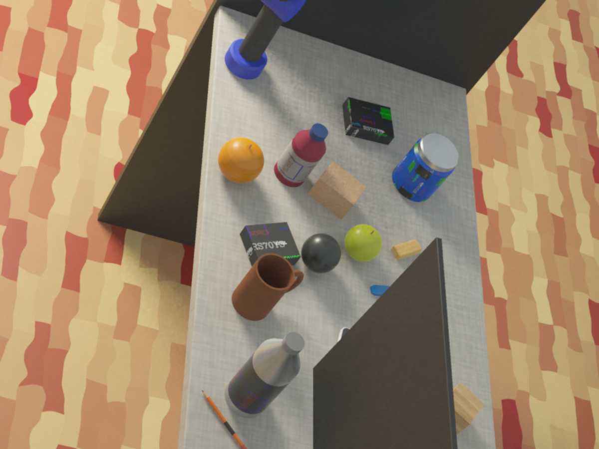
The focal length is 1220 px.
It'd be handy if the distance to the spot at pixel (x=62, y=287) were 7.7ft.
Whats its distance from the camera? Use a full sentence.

The range from the camera to the spot at pixel (x=62, y=287) is 9ft.

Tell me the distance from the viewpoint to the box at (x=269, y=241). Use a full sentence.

In camera coordinates, the box at (x=269, y=241) has a depth of 6.6ft.

